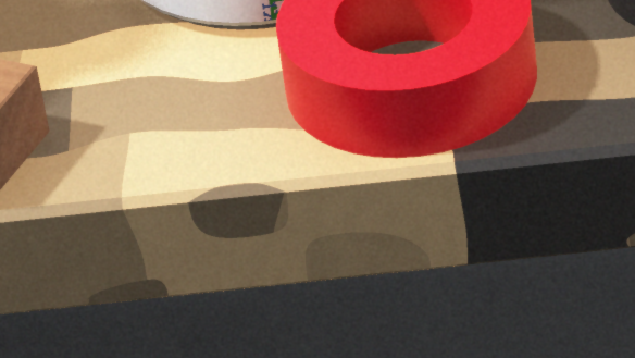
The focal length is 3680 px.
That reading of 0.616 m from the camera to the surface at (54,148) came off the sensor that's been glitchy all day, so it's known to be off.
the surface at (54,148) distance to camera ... 0.85 m
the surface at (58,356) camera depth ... 1.796 m
